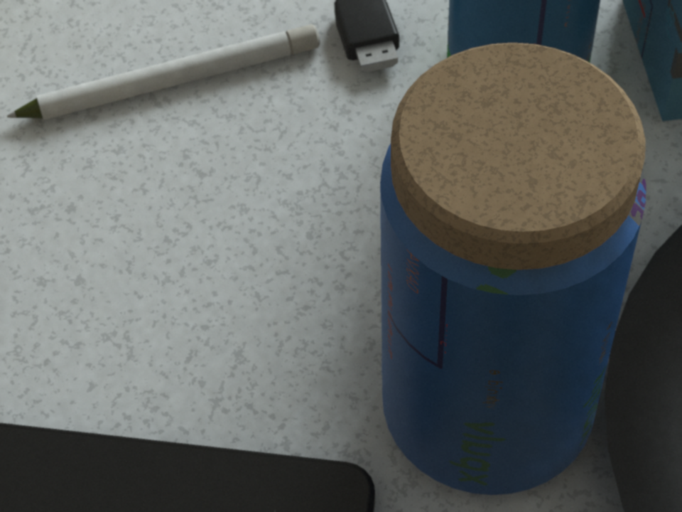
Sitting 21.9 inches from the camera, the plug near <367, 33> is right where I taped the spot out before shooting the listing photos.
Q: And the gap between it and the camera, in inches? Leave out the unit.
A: 21.9
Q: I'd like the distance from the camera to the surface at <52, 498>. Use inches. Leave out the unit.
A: 18
